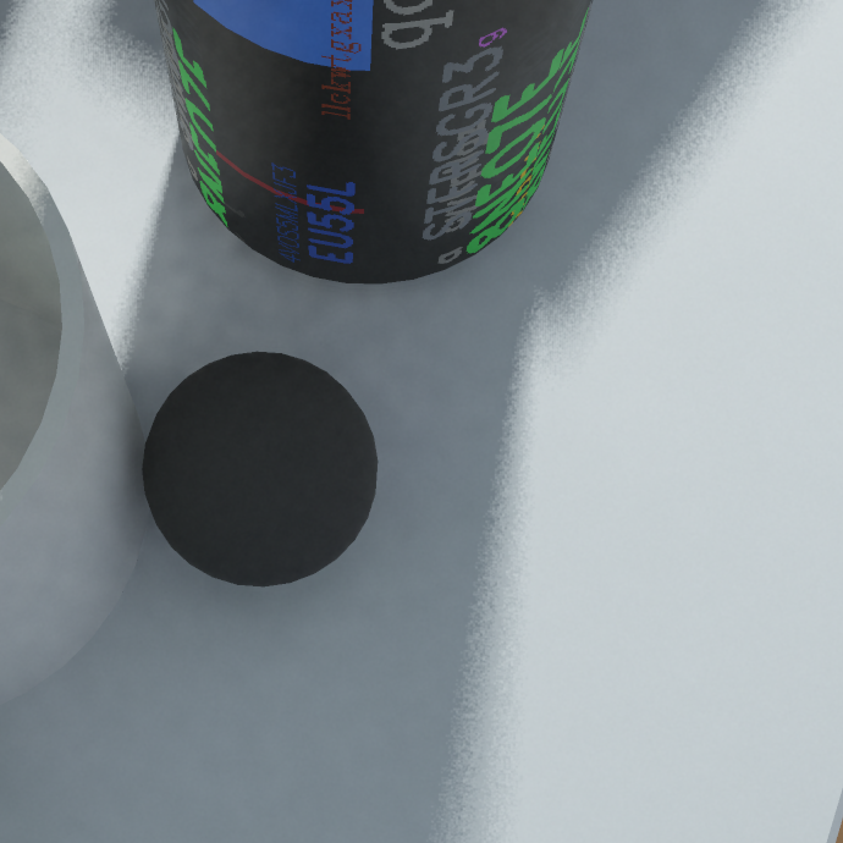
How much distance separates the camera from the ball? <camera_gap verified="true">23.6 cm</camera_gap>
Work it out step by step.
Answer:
Depth = 23.6 cm (as stated)
There's nothing to calculate: the depth is 23.6 cm.
